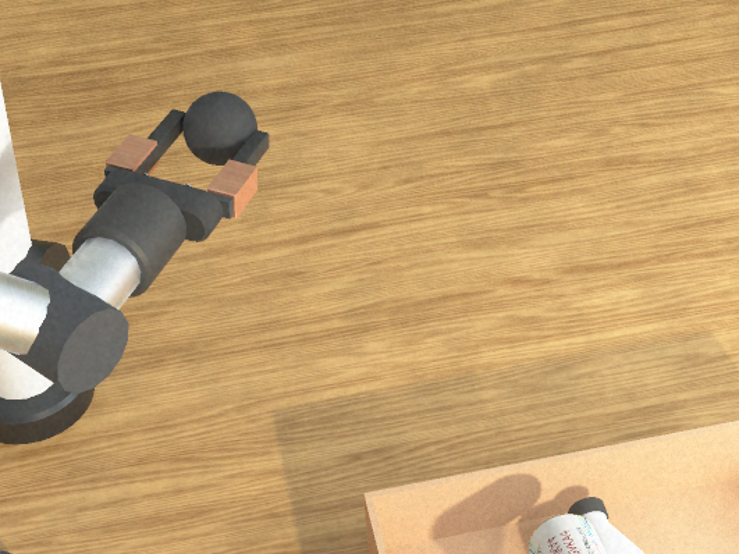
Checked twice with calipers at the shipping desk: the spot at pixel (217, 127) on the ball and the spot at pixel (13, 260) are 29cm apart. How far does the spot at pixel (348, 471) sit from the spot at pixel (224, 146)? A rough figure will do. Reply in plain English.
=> 43cm
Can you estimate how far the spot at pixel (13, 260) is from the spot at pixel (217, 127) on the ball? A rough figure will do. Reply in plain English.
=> The stated value is 29cm.
